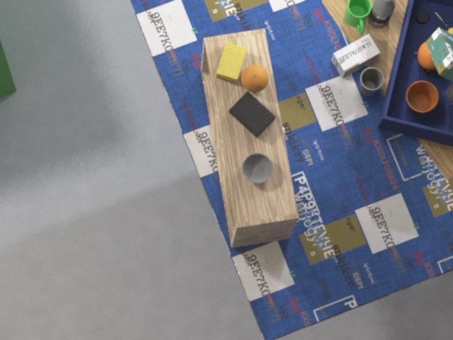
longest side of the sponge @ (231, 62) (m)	0.09
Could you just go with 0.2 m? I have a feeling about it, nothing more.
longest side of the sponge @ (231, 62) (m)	0.09
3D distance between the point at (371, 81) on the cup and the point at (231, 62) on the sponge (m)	0.55
